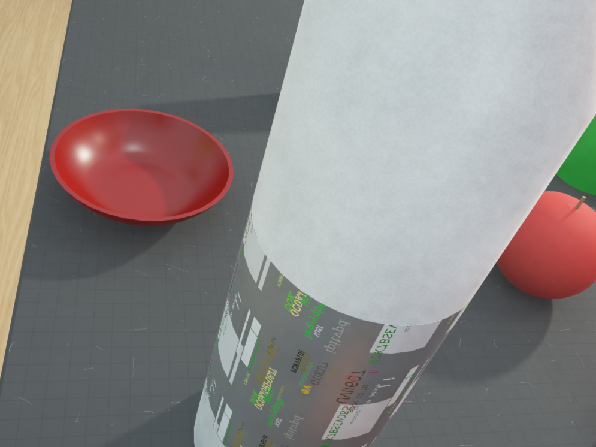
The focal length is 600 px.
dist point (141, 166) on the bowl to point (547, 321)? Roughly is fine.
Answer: 32 cm
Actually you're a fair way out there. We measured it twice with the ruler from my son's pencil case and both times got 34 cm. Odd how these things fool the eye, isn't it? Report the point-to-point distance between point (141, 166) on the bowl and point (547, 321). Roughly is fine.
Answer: 34 cm
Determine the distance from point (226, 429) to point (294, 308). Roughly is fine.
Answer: 10 cm
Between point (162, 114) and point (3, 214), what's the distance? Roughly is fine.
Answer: 133 cm
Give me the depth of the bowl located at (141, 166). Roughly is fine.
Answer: 48 cm
